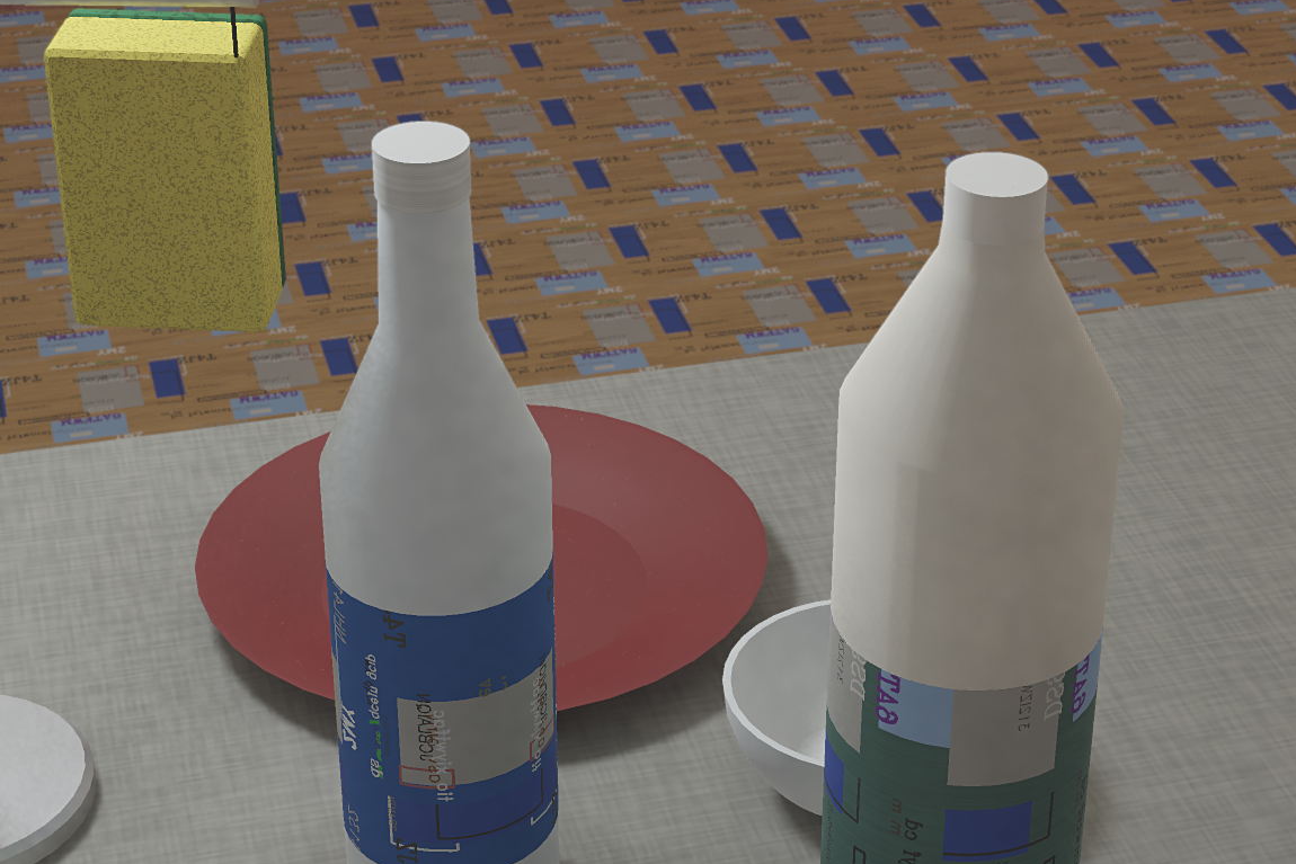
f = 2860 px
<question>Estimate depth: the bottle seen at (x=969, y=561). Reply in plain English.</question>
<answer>Its depth is about 86.3 centimetres.</answer>
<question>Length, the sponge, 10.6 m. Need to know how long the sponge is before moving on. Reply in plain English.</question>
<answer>Roughly 10.6 centimetres. The 10.6 m figure must have the wrong number or unit.</answer>
